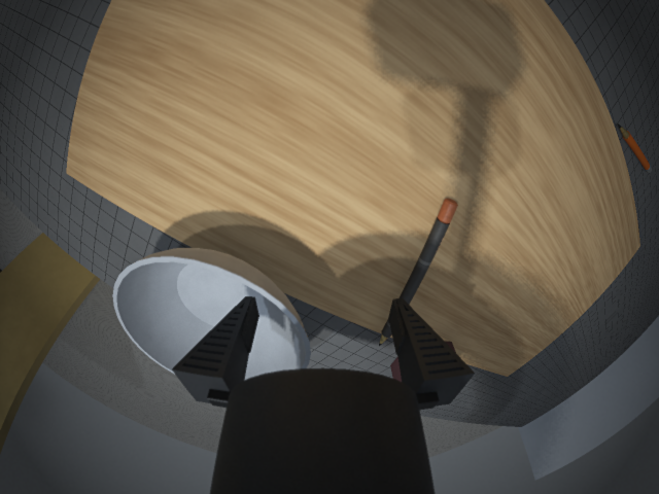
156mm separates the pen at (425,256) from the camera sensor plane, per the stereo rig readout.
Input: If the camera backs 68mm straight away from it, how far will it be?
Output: 224mm.
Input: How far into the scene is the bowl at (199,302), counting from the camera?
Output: About 179mm.
